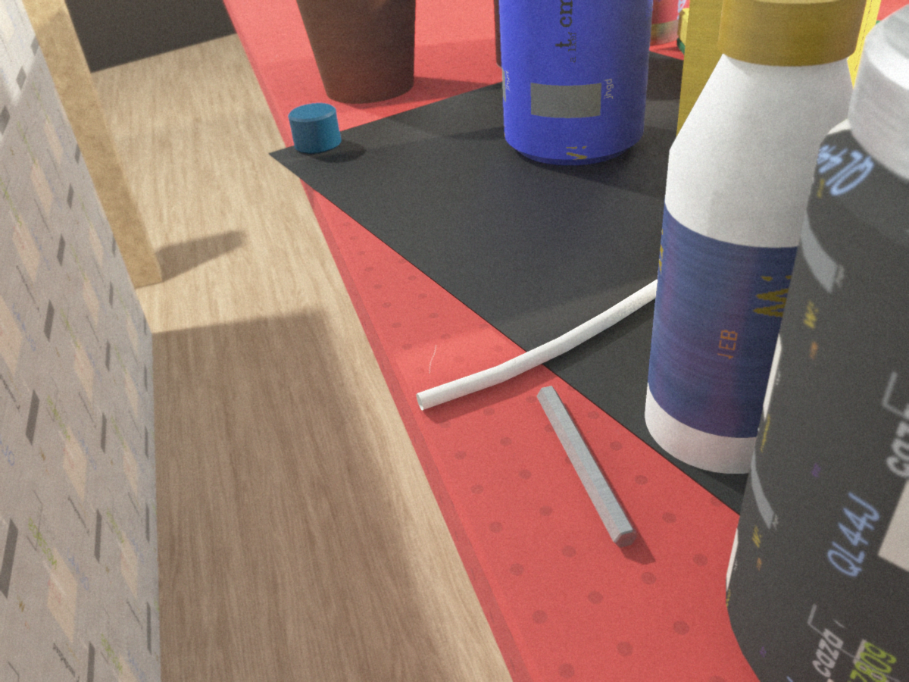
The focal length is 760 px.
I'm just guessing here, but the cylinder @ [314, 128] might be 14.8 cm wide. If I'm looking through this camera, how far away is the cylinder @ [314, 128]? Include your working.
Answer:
Physical span ≈ 2.8 cm
Opposite edges: (291, 132), (338, 124)
Apparent span = sqrt((338 - 291)^2 + (132 - 124)^2) = 48 px
Distance = focal length * physical span / apparent span = 760 * 2.8 / 48 = 44.3 cm
